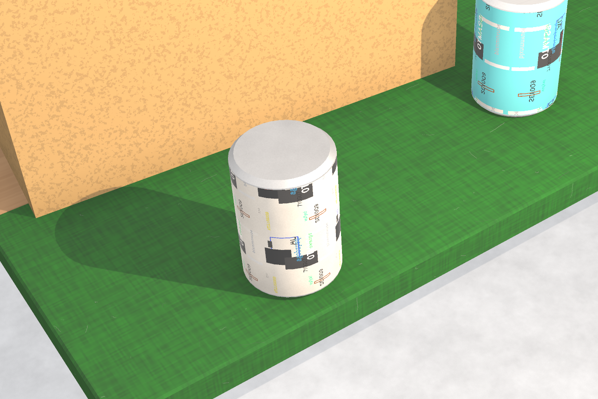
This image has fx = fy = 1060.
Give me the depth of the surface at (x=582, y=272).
The depth of the surface at (x=582, y=272) is 72.6 inches.

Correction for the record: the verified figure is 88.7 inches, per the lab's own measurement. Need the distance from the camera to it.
Along the camera's viewing axis, the surface at (x=582, y=272) is 88.7 inches out.

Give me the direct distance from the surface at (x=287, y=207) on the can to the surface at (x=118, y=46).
The 3D distance between the surface at (x=287, y=207) on the can and the surface at (x=118, y=46) comes to 9.5 inches.

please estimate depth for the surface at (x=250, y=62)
The camera is separated from the surface at (x=250, y=62) by 41.4 inches.

